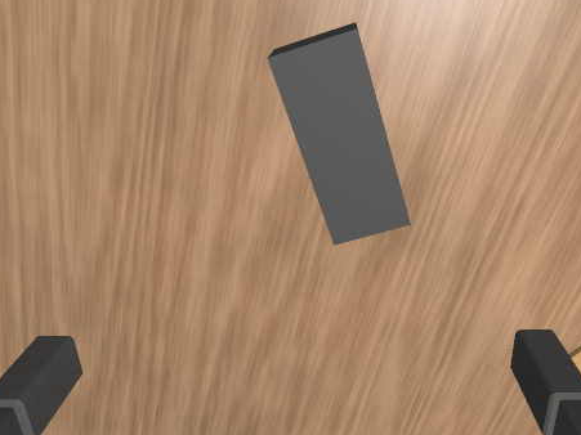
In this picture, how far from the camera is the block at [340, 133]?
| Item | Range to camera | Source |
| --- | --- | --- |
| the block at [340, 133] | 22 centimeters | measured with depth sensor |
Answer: 22 centimeters
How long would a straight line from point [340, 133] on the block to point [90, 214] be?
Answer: 13.9 centimeters
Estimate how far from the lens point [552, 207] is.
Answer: 25.1 centimeters
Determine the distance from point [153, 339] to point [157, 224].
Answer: 7.6 centimeters
